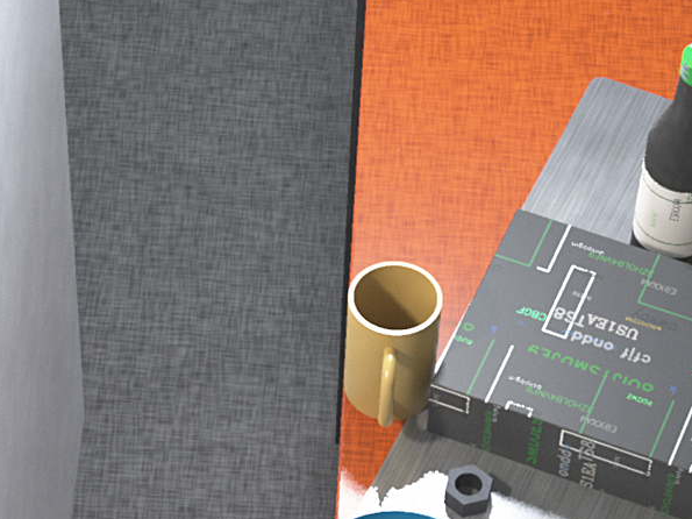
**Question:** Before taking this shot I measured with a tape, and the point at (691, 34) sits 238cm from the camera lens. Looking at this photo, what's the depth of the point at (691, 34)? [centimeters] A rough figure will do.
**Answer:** That's given as 238cm.

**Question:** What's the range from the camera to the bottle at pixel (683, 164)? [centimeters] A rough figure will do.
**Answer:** It's 209cm away.

